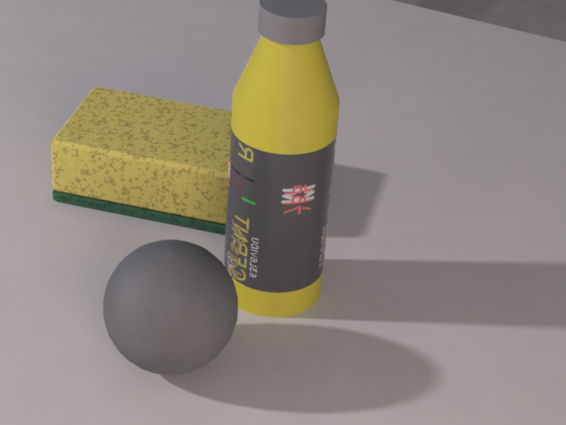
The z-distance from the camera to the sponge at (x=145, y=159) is 72.1 centimeters.
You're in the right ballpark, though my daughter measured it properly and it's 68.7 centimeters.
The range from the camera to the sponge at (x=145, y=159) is 68.7 centimeters.
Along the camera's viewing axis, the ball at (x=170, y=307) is 57 centimeters out.
